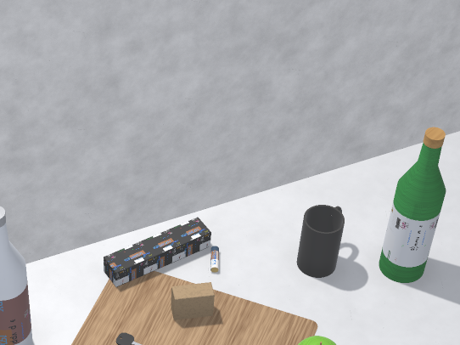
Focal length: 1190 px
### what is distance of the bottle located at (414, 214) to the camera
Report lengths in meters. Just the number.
1.89

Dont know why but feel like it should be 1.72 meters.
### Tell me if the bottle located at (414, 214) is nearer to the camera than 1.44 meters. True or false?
false

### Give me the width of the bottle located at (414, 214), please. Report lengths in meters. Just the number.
0.07

